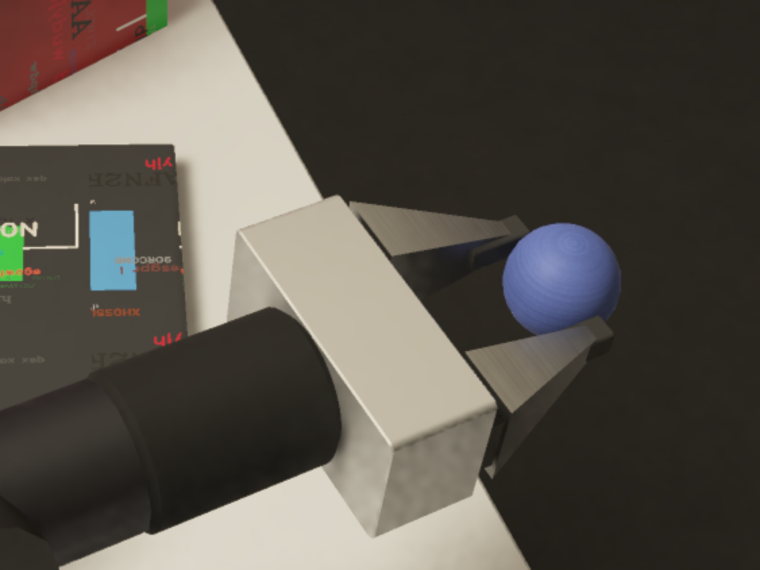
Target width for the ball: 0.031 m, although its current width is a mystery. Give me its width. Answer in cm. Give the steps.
Distance ≈ 66.1 cm
Opposite edges: (504, 288), (617, 264)
Span in the image = √((617 - 504)² + (288 - 264)²) = 116 px
Focal length ≈ 1980 px
Real span = distance · span in the image / focal length = 66.1 · 116 / 1980 = 3.9 cm
